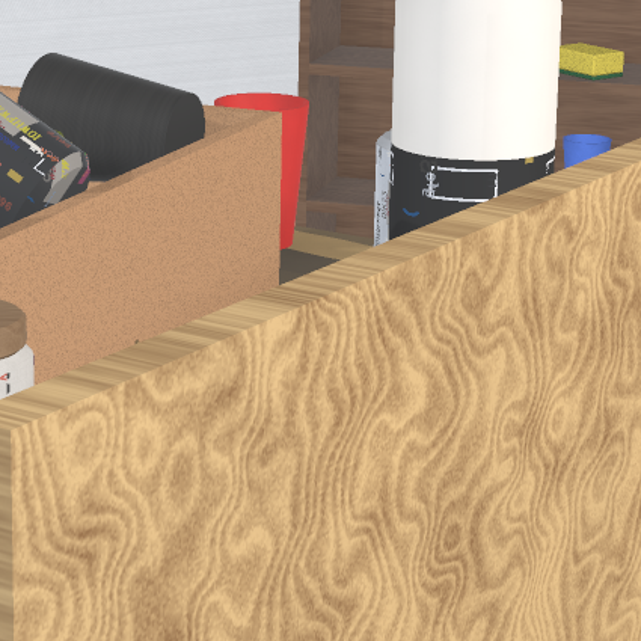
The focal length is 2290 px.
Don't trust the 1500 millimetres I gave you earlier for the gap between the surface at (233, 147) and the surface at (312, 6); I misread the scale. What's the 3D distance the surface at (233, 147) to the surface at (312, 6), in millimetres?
~1996 millimetres
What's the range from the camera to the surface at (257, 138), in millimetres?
~1464 millimetres
